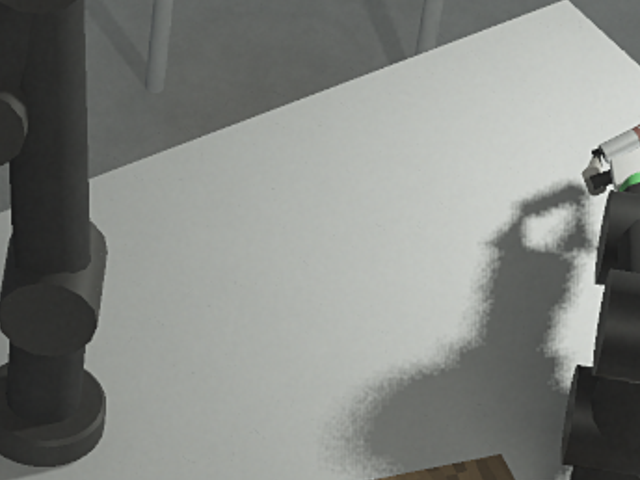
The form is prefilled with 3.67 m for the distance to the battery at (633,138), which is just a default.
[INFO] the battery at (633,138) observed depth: 3.48 m
